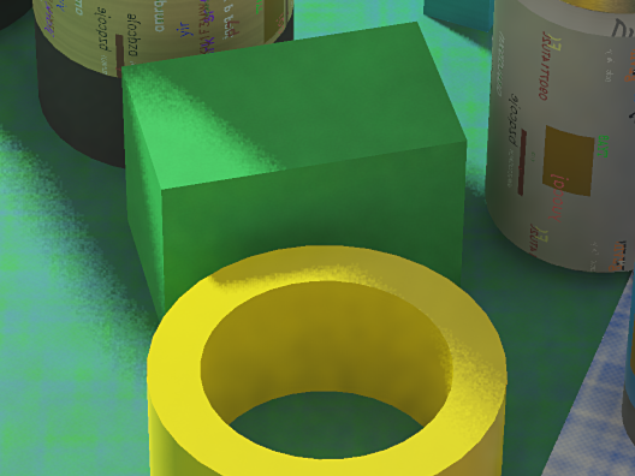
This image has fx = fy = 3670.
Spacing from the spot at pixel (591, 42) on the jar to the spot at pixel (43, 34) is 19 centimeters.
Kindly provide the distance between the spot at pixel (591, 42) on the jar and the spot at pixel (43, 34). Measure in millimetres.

190 mm

